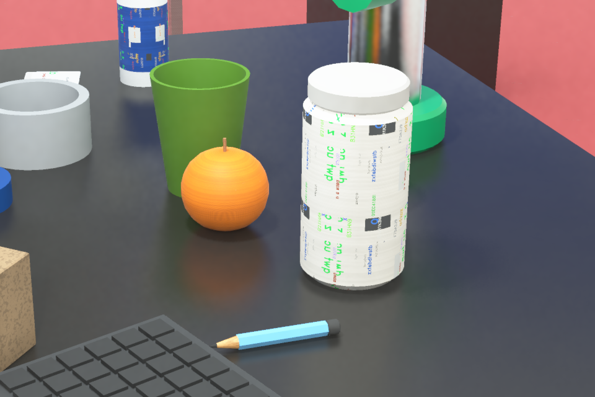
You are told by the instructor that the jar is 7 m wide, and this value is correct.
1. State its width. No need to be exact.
That 7 m doesn't fit this picture. I'd estimate 7 cm.
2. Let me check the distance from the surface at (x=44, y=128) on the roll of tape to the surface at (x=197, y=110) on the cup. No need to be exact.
15 cm
